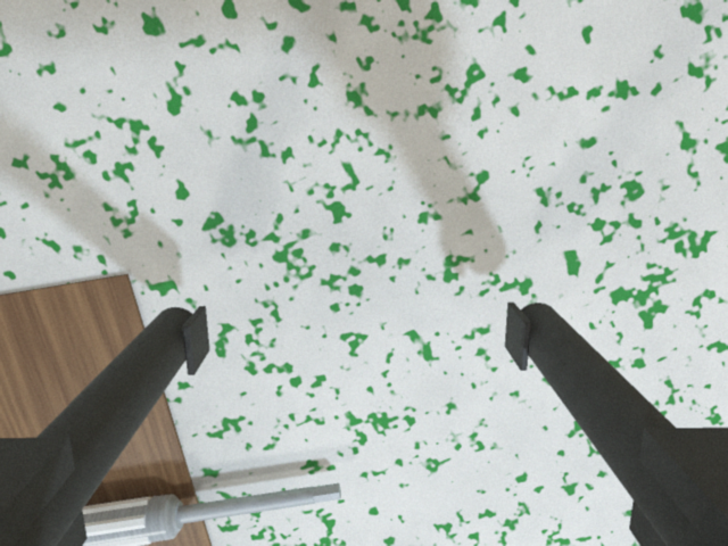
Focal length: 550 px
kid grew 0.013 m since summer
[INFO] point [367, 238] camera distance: 0.185 m.
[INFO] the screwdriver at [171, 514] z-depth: 0.2 m.
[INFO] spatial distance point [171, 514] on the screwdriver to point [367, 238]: 0.124 m.
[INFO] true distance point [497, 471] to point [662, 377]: 0.073 m.
